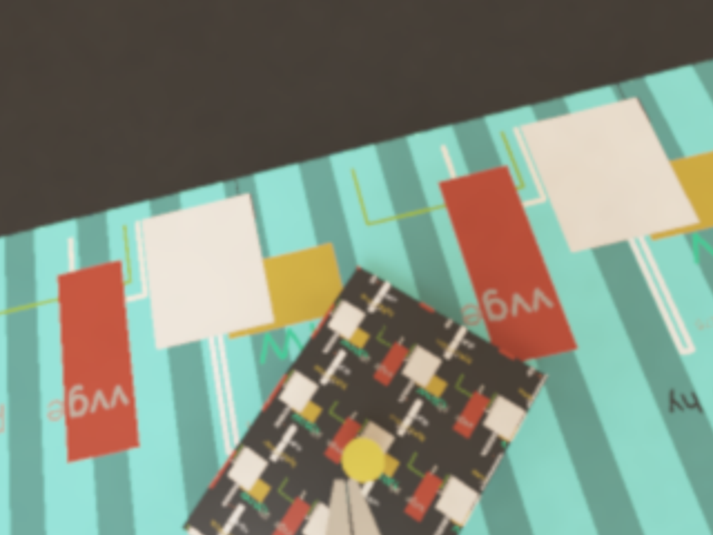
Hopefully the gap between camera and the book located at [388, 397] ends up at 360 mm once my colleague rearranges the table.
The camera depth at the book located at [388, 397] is 251 mm.
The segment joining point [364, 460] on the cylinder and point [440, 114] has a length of 1219 mm.
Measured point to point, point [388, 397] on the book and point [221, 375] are 106 mm apart.
